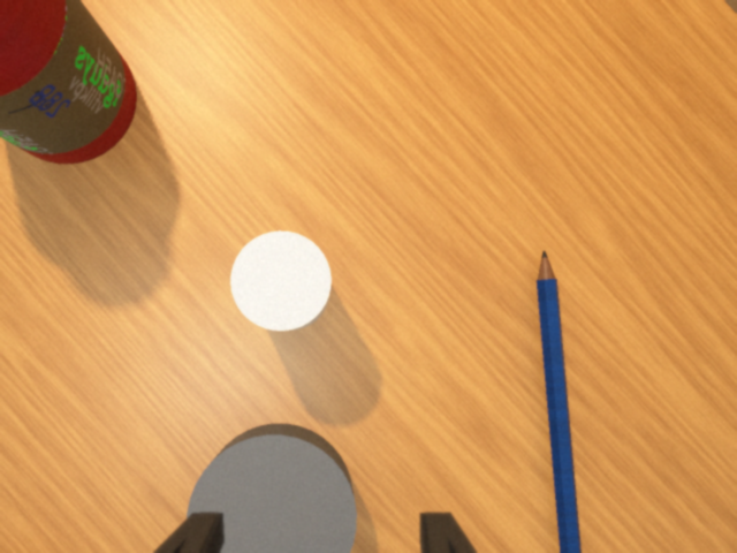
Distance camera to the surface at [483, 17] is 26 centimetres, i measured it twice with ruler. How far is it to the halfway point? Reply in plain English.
It works out to 13 centimetres.

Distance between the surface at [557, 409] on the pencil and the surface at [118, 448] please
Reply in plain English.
I get 15.6 centimetres.

